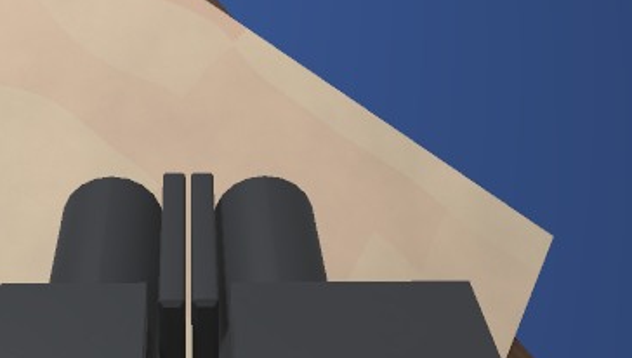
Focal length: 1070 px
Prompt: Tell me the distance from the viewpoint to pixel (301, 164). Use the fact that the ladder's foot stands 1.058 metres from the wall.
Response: 0.491 metres.

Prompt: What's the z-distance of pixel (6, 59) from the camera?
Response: 0.446 metres.

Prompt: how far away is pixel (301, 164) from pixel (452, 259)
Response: 0.084 metres.

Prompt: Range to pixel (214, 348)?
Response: 0.1 metres.

